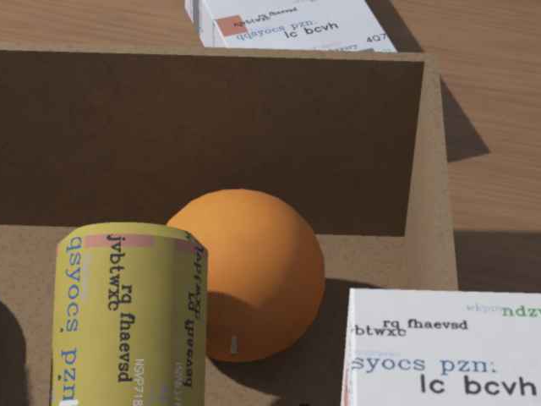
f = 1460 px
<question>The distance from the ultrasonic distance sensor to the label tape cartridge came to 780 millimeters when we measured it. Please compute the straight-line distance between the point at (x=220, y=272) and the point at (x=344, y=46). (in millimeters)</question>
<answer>As the crow flies, the point at (x=220, y=272) to the point at (x=344, y=46) is 223 millimeters.</answer>
